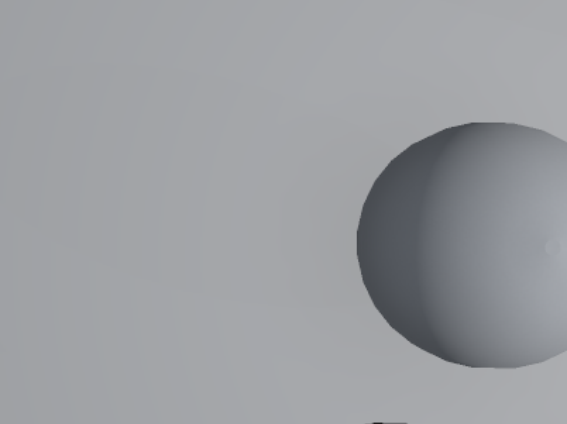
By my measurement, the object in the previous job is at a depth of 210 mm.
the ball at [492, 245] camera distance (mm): 130
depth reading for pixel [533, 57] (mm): 202
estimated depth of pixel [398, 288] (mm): 144
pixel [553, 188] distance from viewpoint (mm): 133
